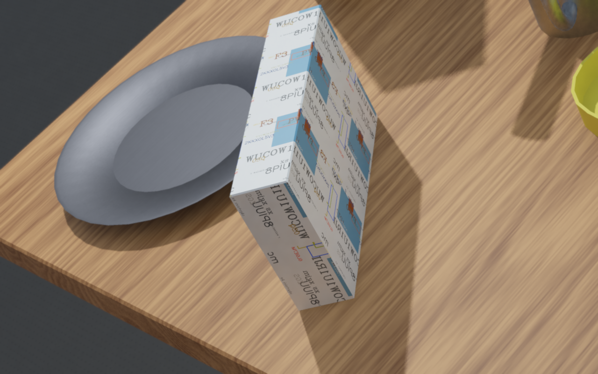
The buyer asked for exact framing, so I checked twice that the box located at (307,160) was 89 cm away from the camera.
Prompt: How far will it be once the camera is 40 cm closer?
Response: 49 cm

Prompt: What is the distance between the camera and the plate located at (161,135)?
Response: roughly 112.8 cm

